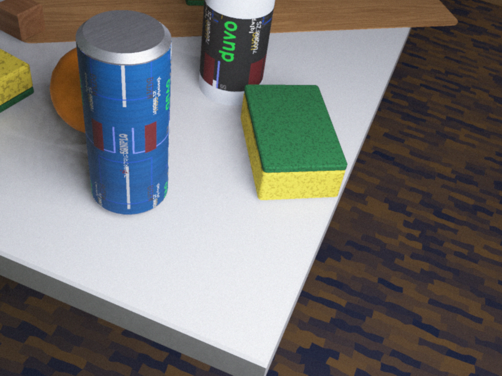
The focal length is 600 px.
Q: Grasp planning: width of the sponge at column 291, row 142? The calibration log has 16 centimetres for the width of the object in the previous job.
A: The true width of the sponge at column 291, row 142 is 7.2 centimetres.
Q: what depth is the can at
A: The range from the camera to the can is 34.3 centimetres.
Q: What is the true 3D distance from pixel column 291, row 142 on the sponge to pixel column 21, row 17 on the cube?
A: Measured in 3D, the distance from pixel column 291, row 142 on the sponge to pixel column 21, row 17 on the cube is 27.2 centimetres.
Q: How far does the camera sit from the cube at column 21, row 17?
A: In camera coordinates, the cube at column 21, row 17 has a depth of 51.9 centimetres.
